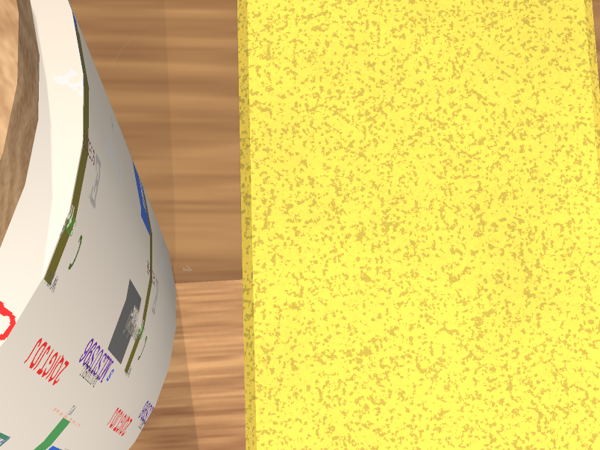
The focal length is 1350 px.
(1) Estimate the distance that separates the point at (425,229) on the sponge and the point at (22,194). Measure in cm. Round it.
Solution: about 12 centimeters
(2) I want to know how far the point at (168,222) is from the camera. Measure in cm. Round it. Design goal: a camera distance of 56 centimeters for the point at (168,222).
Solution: about 28 centimeters
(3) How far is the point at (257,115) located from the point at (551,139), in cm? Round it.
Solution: about 6 centimeters
